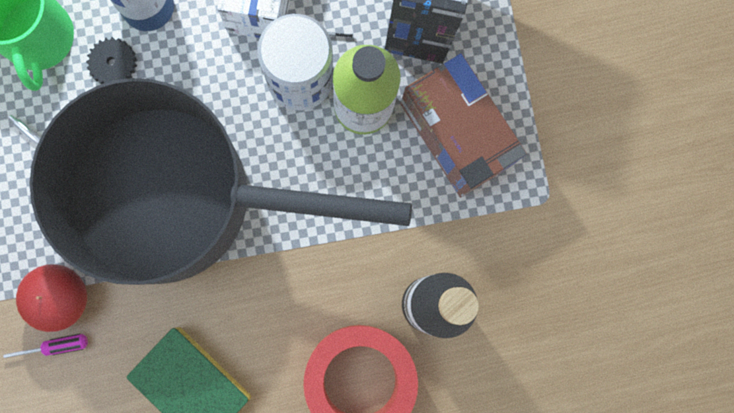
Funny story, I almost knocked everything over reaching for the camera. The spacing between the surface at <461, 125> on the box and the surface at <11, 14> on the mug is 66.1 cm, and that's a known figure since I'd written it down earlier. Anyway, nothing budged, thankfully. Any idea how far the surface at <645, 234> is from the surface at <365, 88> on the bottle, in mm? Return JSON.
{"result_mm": 467}
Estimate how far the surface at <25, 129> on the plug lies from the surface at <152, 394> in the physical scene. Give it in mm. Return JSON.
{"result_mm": 410}
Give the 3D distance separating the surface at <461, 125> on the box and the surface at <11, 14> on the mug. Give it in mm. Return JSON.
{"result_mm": 661}
